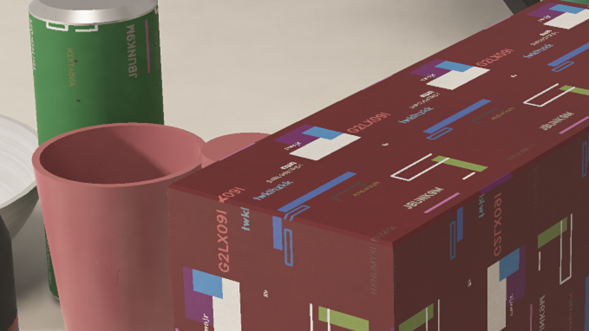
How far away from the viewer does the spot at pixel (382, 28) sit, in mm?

About 1272 mm.

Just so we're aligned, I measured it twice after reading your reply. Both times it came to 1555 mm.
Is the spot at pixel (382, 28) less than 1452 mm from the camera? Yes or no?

No.

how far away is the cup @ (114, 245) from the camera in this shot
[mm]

About 1012 mm.

